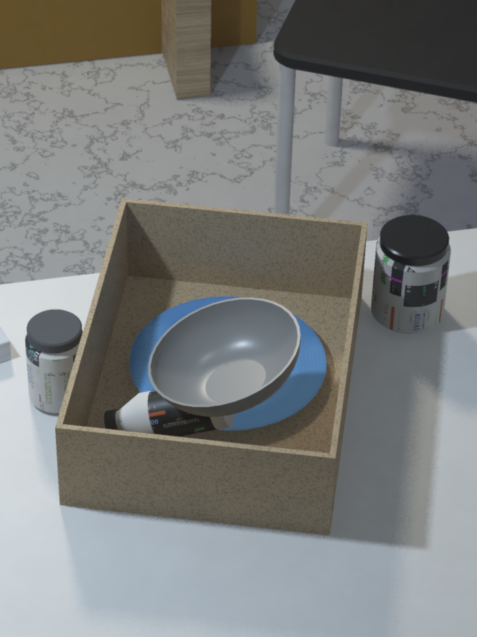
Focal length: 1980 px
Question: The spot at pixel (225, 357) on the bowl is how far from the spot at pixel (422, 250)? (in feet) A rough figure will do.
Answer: About 1ft, straight-line.

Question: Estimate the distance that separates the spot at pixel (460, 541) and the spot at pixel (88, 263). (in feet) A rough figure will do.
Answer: Looks like 5ft.

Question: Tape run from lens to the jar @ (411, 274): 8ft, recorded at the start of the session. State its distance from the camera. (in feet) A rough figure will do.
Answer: You said it's 8ft.

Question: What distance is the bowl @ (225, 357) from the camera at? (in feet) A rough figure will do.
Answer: It's 8ft away.

